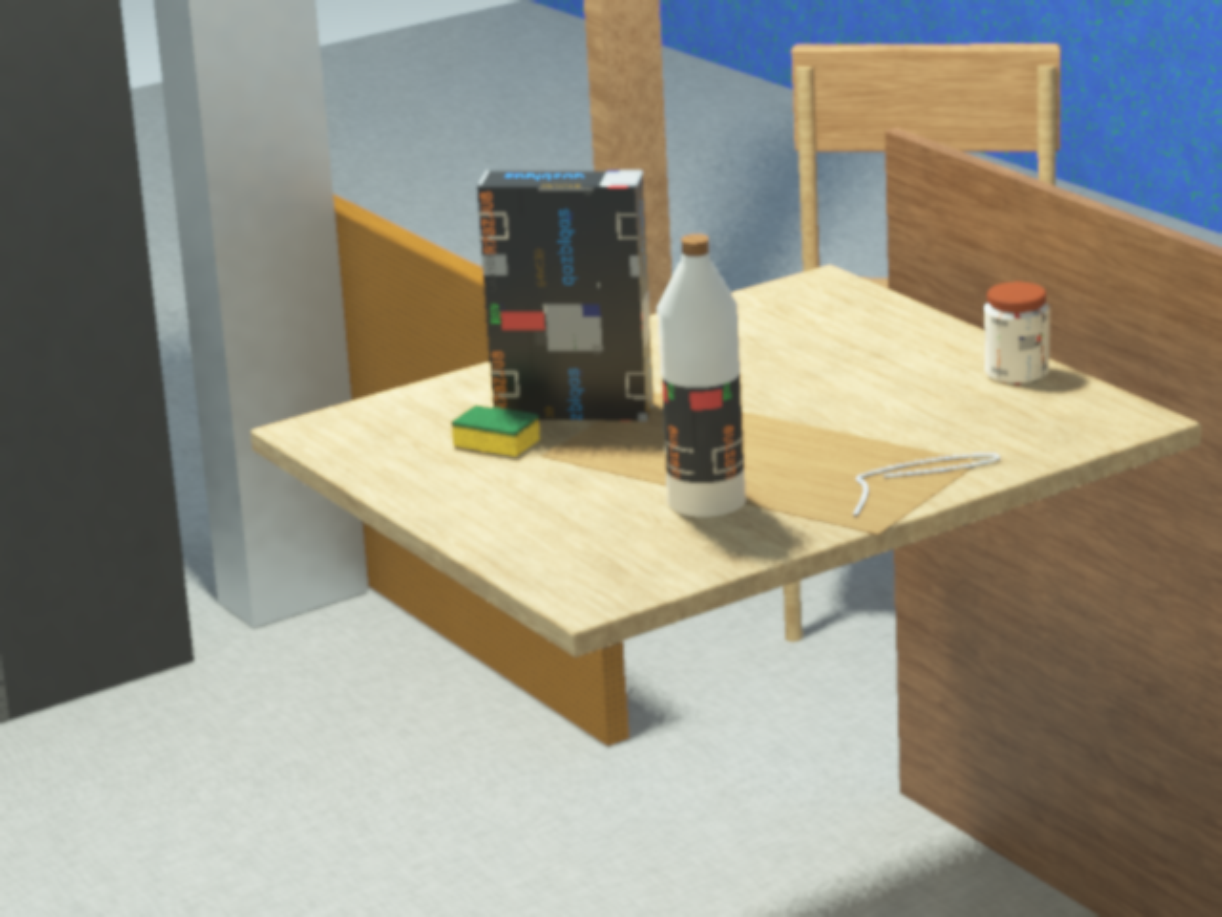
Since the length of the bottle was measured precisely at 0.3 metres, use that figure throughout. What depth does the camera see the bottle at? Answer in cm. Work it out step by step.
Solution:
True span = 30.0 cm (your figure)
Endpoints: (695, 235), (706, 514)
Span in pixels = sqrt((706 - 695)^2 + (514 - 235)^2) = 279 px
Focal length ≈ 3420 px
Depth = focal length * true span / span in pixels = 3420 * 30.0 / 279 = 367.7 cm
